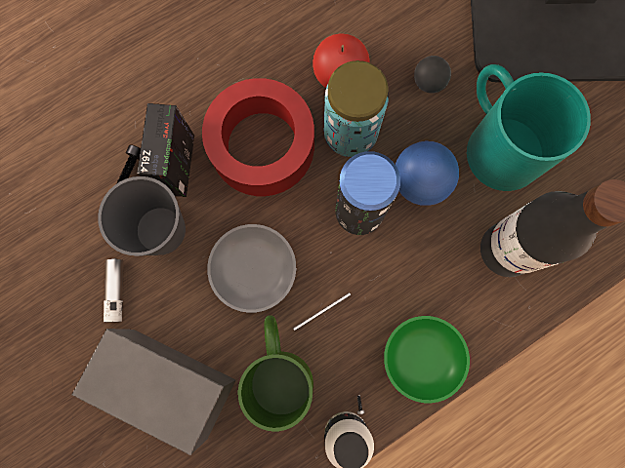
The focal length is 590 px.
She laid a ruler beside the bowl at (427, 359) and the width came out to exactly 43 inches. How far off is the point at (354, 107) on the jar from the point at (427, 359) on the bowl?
10.5 inches
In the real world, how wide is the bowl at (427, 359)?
Roughly 3.3 inches. The 43 inches figure must have the wrong number or unit.
